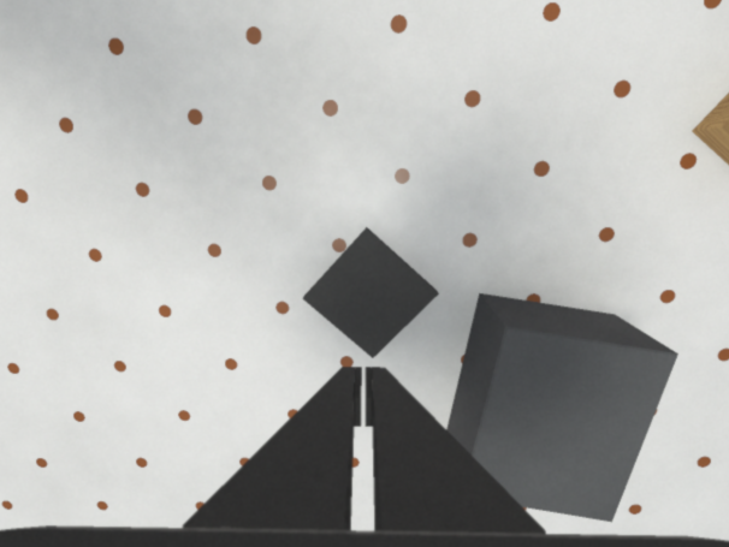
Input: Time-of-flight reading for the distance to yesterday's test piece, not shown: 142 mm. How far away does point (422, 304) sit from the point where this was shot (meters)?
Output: About 0.205 m from the camera.
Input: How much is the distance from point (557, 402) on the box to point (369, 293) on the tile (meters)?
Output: About 0.098 m, straight-line.
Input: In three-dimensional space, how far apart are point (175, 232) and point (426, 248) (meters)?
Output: About 0.133 m, straight-line.
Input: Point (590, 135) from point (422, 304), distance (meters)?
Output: They're about 0.113 m apart.
